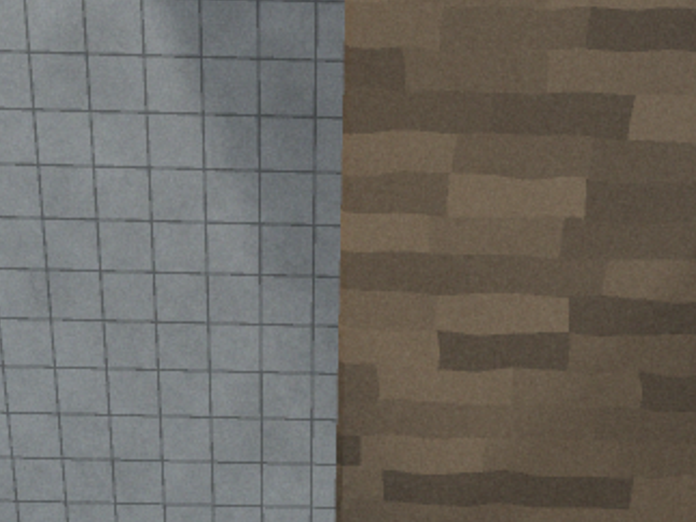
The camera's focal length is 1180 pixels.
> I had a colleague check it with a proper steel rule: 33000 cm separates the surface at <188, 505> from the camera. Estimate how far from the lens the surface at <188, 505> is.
Roughly 115.2 cm. The 33000 cm figure must have the wrong number or unit.
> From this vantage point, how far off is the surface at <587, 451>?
32.5 cm
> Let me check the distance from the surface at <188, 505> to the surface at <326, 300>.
25.5 cm
